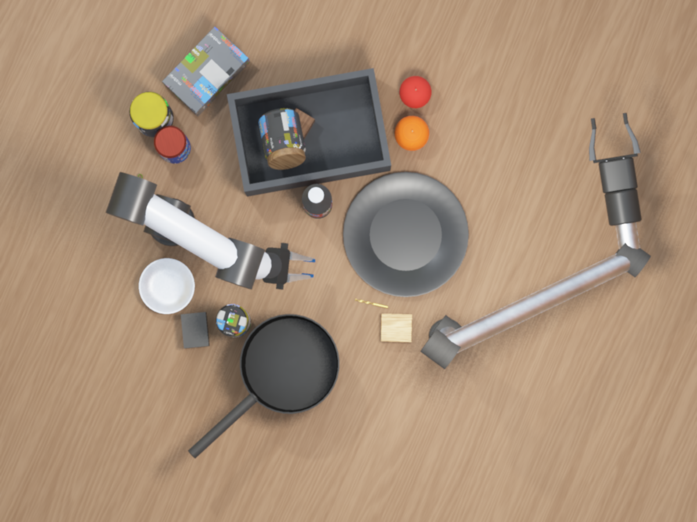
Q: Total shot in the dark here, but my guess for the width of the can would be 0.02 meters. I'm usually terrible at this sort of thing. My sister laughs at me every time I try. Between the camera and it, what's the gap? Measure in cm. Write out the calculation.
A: True size ~ 6.5 cm
Edge pixels: (159, 154), (185, 135)
Size in pixels = sqrt((185 - 159)**2 + (154 - 135)**2) = 32 px
Focal length ~ 2190 px
Depth = focal length * true size / size in pixels = 2190 * 6.5 / 32 = 444.8 cm
